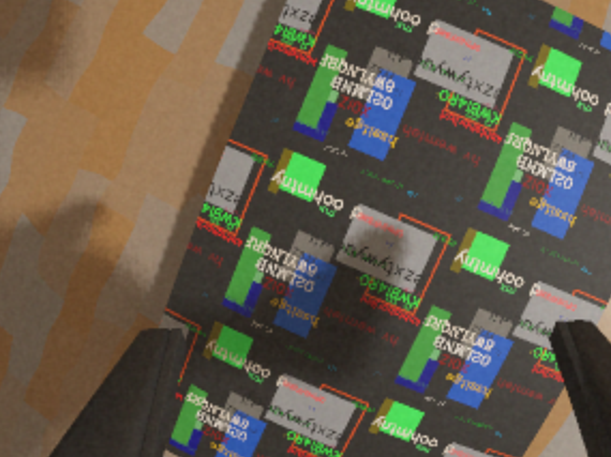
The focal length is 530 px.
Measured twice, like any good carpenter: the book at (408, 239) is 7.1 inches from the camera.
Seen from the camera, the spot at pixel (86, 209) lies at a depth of 8.7 inches.
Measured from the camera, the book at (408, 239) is 7.1 inches away.
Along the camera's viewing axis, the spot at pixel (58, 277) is 9 inches out.
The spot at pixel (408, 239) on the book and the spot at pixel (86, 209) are 5.5 inches apart.
